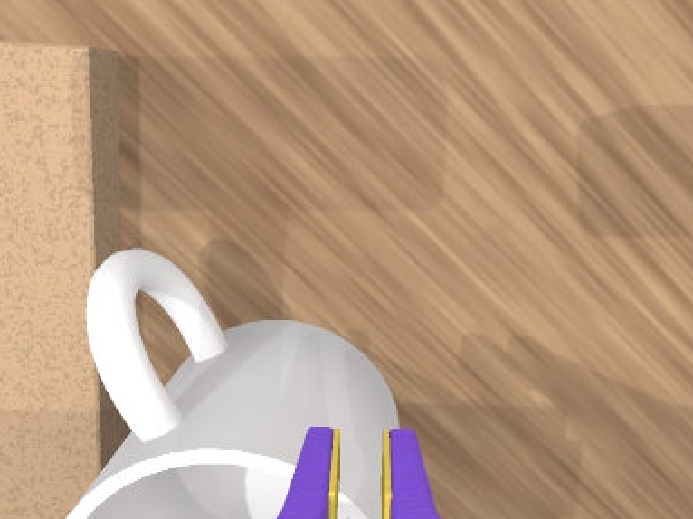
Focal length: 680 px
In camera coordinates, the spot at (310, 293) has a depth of 203 millimetres.
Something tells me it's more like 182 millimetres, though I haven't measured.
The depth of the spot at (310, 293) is 203 millimetres.
